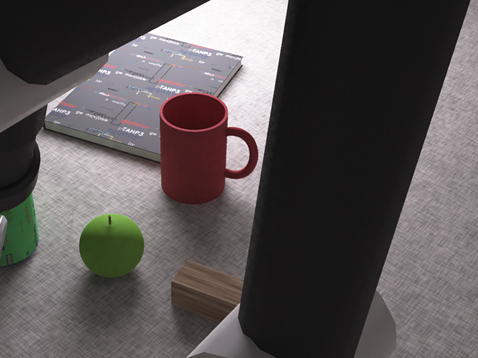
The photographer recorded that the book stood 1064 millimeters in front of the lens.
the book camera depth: 1064 millimeters
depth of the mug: 874 millimeters
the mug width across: 105 millimeters
